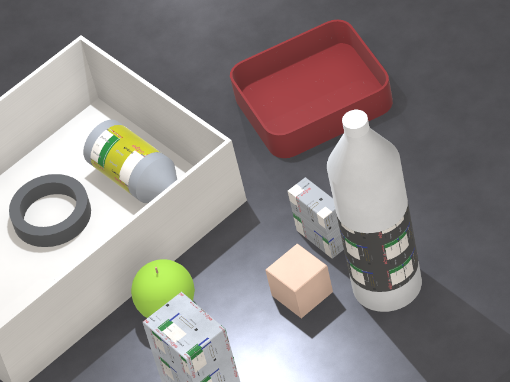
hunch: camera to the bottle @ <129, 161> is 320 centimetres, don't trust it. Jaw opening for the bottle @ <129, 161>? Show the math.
Depth ≈ 323.5 cm
Edges: (114, 182), (144, 141)
Size in the image = √((144 - 114)² + (182 - 141)²) = 51 px
Focal length ≈ 2470 px
Actual size = depth × size in the image / focal length = 323.5 × 51 / 2470 = 6.7 cm
